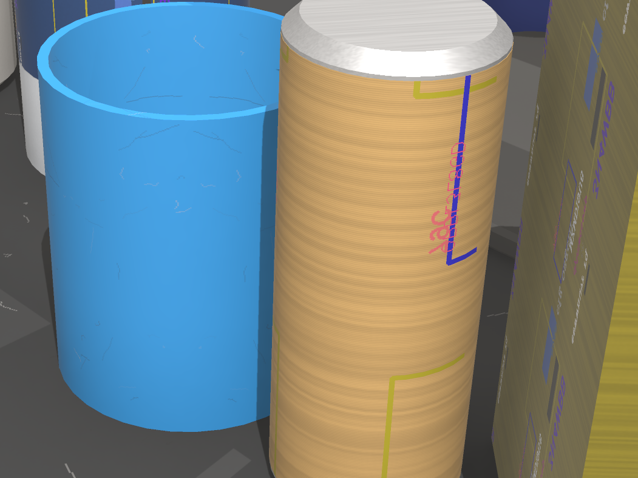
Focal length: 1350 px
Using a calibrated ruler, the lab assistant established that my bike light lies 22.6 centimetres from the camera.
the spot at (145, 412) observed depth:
38.4 centimetres
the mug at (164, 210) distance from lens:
34.9 centimetres
